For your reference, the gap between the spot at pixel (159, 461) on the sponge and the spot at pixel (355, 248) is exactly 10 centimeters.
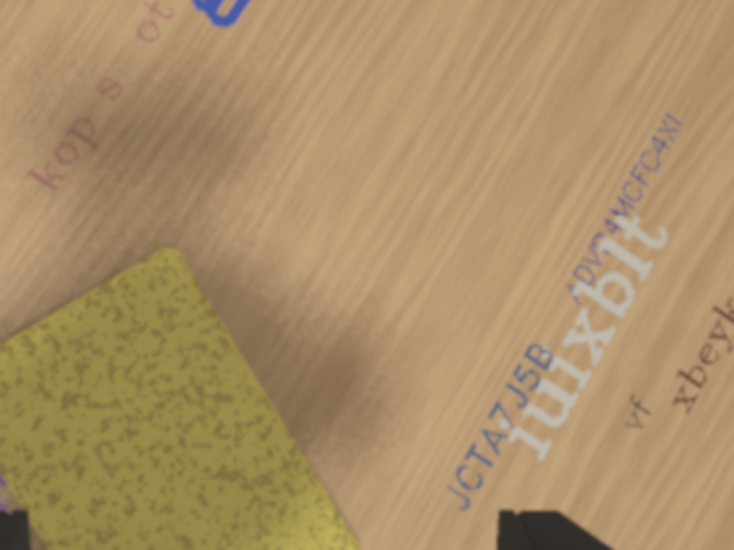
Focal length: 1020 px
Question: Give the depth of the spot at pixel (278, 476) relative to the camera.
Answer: Approx. 29 centimeters

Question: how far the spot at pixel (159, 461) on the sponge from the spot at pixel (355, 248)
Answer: 10 centimeters

